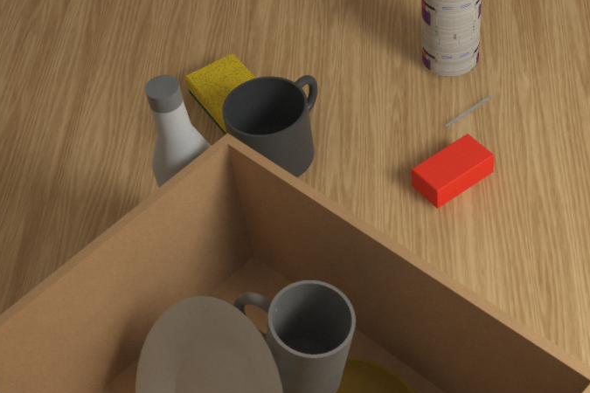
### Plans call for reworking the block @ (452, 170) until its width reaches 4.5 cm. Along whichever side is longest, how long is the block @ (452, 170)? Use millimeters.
About 85 mm.

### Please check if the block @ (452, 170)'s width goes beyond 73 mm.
No.

